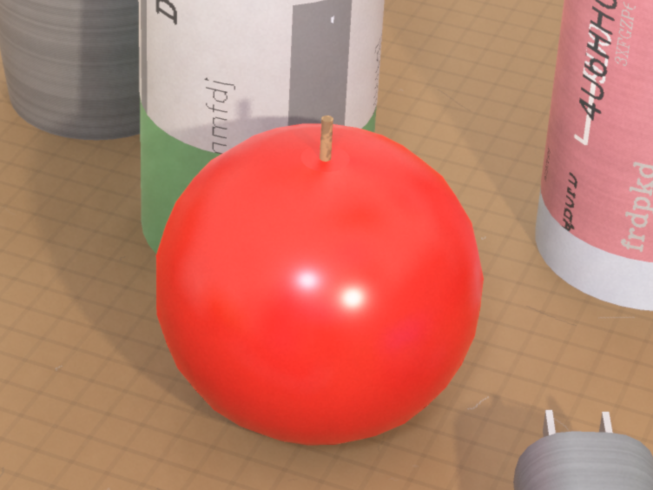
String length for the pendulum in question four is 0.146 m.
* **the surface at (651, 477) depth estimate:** 0.428 m.
